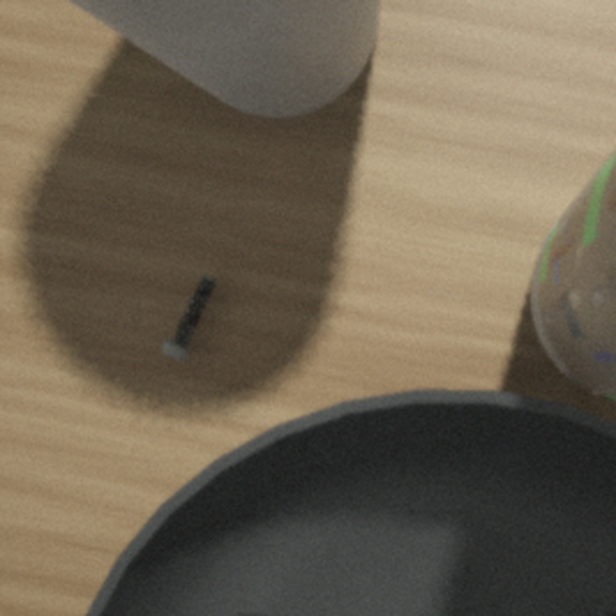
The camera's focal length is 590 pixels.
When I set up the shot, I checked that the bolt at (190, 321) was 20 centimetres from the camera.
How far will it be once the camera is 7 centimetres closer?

Going by the figure you gave, it's 13 centimetres.

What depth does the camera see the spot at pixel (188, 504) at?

The camera is 15.1 centimetres from the spot at pixel (188, 504).

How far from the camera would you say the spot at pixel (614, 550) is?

15.5 centimetres.

